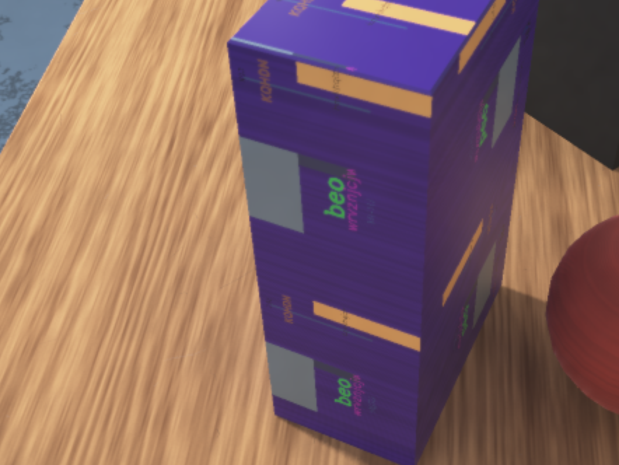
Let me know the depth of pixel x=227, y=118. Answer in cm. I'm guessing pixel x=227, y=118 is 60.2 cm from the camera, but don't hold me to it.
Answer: 50.5 cm
